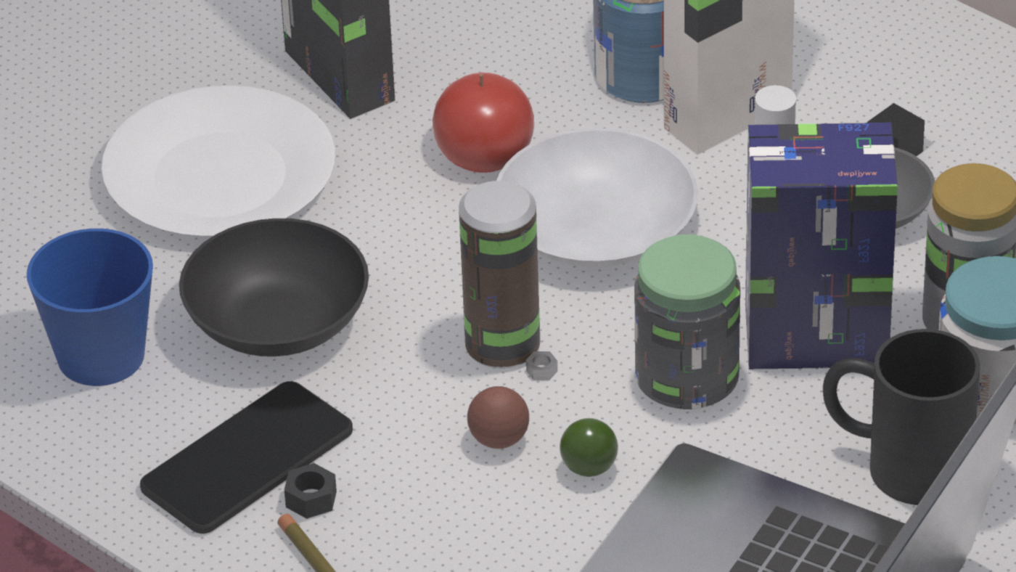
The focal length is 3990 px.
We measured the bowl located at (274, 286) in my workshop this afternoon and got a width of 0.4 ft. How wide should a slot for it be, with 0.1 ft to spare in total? 0.5 ft
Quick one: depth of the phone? 8.2 ft
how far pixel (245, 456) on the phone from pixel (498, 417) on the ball 0.5 ft
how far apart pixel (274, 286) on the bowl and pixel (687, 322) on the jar 1 ft
